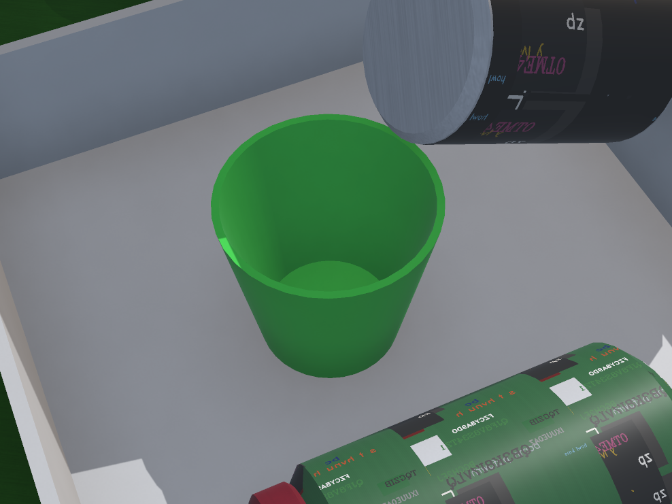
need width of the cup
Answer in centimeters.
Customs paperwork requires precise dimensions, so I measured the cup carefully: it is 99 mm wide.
9.9

